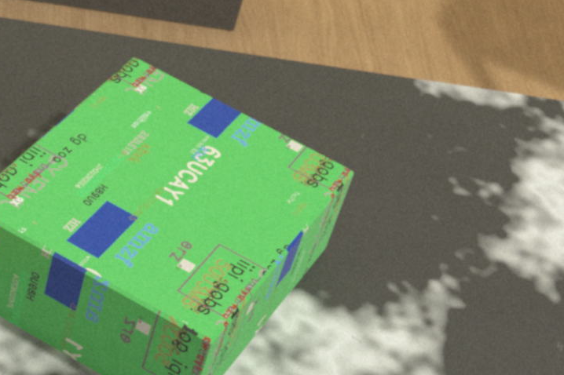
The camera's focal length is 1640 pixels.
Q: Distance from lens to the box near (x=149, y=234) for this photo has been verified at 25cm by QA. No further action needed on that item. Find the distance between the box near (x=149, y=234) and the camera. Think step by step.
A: Distance from the camera = 25.0 cm, as given
There's nothing to calculate: the depth is 25.0 cm.
